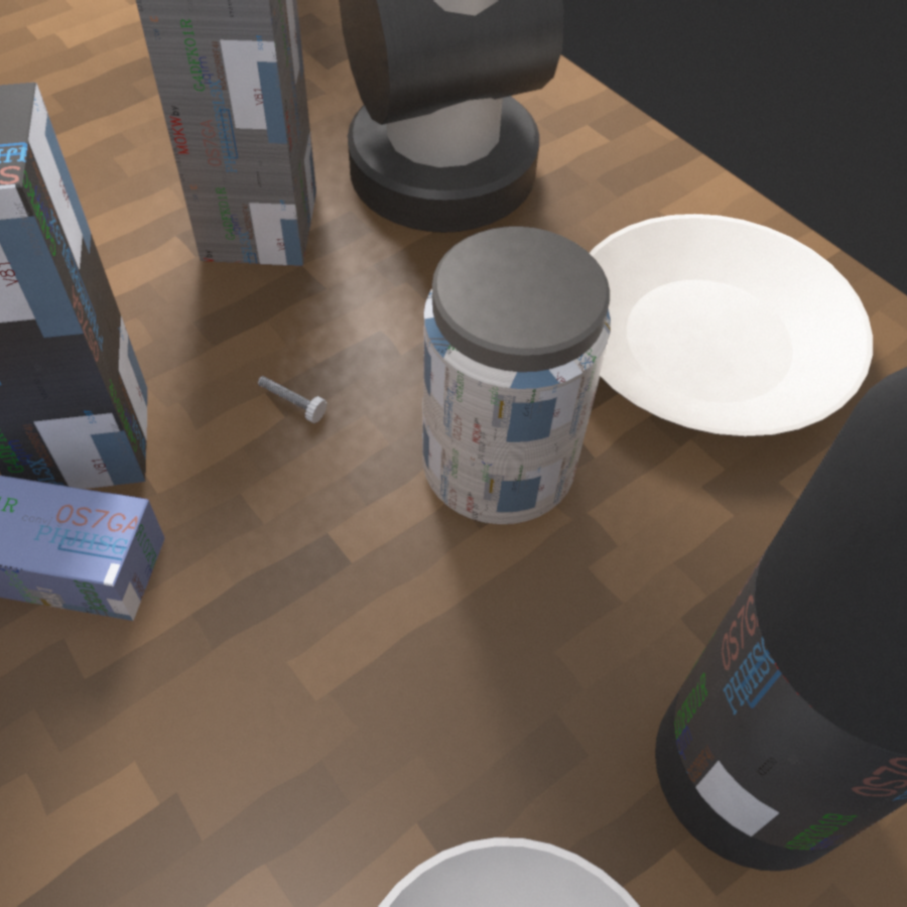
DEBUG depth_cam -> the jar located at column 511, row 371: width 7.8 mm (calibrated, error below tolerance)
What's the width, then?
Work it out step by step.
7.8 mm can't be right, so I'll go by the picture.
Depth ≈ 42.9 cm
Edge pixels: (423, 372), (598, 377)
Apparent size = √((598 - 423)² + (377 - 372)²) = 175 px
Focal length ≈ 950 px
True size = depth × apparent size / focal length = 42.9 × 175 / 950 = 7.9 cm
